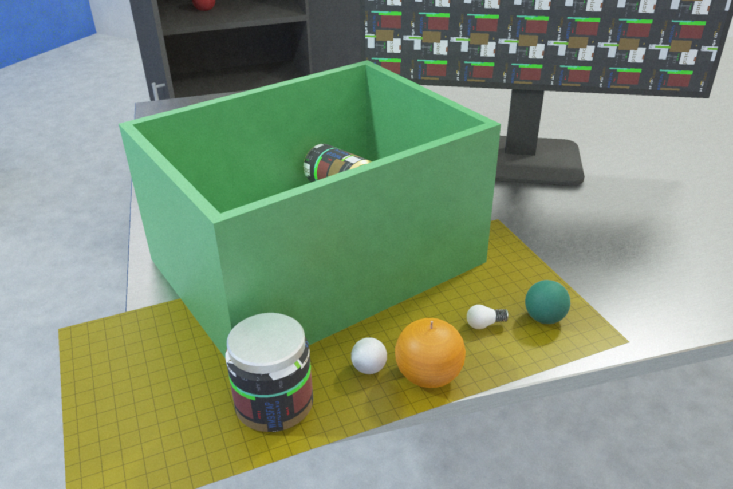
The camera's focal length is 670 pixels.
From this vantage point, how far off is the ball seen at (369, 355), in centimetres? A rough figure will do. 78 cm
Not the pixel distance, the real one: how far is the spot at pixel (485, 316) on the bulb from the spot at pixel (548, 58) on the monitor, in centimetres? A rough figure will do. 52 cm
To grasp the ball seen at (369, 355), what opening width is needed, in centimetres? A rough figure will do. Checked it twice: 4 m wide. I think there's been a mix-up: it looks like 4 cm, not 4 m.
